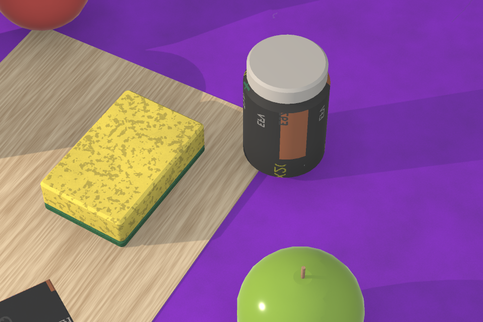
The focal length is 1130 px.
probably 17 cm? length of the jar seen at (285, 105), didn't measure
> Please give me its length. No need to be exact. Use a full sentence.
Along its longest axis, the jar seen at (285, 105) measures 11 cm.
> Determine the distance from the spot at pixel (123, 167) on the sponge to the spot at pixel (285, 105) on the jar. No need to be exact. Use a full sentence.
The segment joining the spot at pixel (123, 167) on the sponge and the spot at pixel (285, 105) on the jar has a length of 13 cm.
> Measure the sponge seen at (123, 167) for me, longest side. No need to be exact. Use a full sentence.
The true length of the sponge seen at (123, 167), not its pixel size, is 11 cm.
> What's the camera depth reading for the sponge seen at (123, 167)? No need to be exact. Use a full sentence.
The sponge seen at (123, 167) has a depth from the camera of 82 cm.
